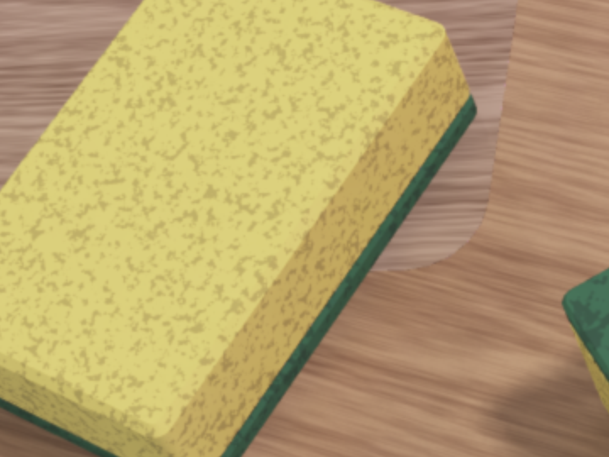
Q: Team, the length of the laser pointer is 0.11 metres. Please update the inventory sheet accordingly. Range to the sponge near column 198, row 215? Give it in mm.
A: 573
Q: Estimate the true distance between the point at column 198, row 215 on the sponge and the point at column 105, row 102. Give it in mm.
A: 41
